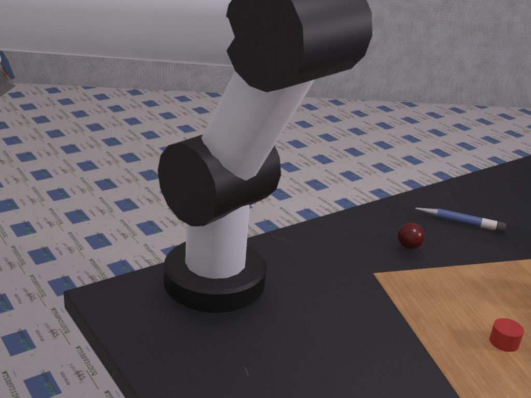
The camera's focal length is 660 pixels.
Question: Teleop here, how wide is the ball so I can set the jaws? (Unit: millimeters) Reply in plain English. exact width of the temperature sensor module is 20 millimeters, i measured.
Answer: My estimate is 38 millimeters.

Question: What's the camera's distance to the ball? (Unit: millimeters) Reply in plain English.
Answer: 978 millimeters from the camera.

